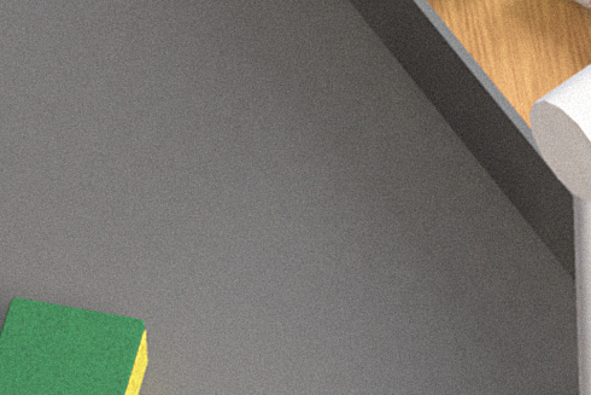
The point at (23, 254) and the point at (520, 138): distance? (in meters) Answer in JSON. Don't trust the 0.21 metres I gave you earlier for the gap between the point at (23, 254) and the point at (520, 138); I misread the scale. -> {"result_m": 0.28}
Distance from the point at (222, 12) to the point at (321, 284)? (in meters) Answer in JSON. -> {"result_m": 0.2}
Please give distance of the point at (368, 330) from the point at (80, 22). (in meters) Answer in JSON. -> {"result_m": 0.27}
